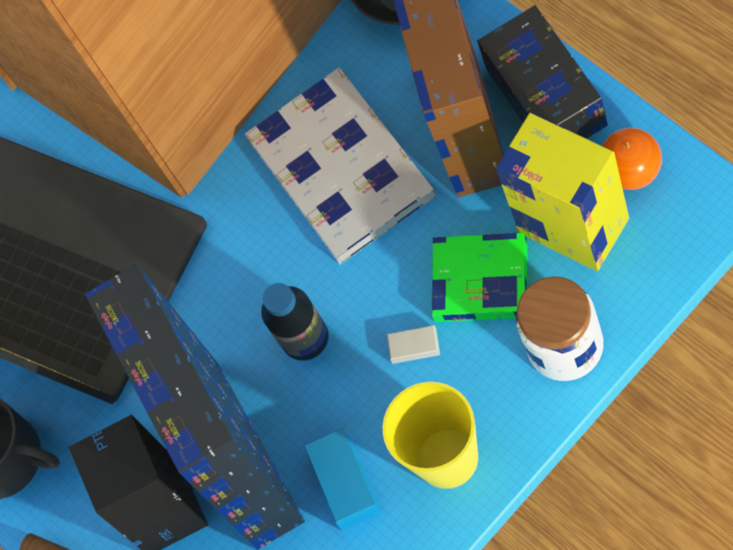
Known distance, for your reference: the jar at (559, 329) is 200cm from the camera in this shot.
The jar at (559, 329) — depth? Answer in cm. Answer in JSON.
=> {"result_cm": 200}
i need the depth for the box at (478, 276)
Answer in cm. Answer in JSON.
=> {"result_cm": 212}
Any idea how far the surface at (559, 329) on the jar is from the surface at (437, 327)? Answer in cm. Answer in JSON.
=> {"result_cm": 17}
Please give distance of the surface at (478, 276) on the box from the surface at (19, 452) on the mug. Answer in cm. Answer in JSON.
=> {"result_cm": 46}
